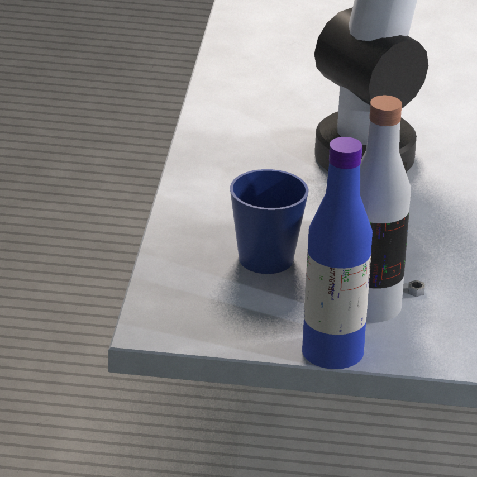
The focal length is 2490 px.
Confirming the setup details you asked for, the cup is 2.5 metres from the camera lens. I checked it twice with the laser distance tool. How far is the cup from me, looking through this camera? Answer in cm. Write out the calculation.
Distance = 250.0 cm (as stated)
There's nothing to calculate: the depth is 250.0 cm.
